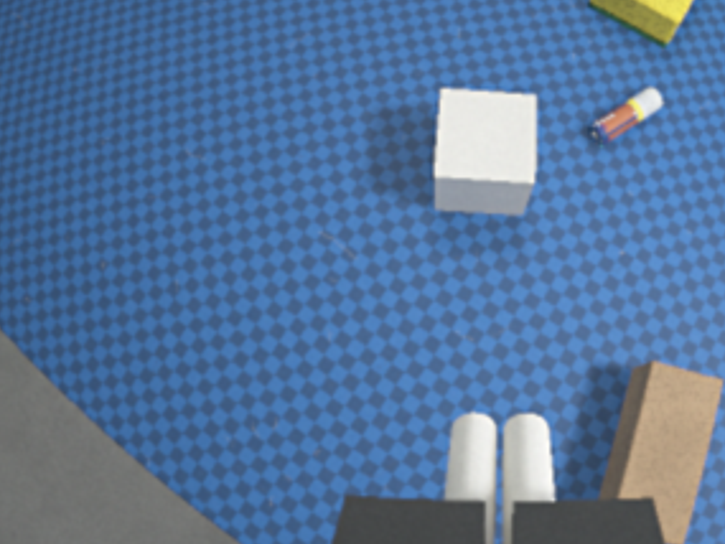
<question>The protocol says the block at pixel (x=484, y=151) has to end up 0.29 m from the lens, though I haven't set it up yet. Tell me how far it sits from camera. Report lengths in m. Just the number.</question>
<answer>0.323</answer>
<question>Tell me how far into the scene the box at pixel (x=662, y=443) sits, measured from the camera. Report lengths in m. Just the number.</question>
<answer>0.29</answer>
